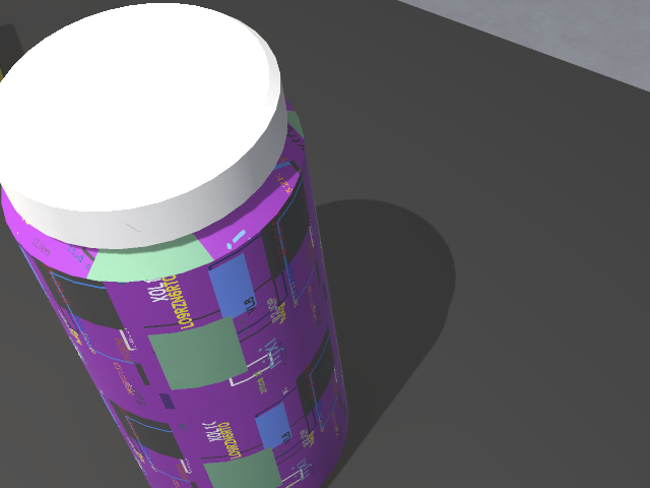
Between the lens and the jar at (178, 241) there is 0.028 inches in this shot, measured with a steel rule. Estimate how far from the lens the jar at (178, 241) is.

0.028 inches can't be right. It looks like about 7.4 inches.

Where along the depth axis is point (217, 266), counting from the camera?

7.5 inches

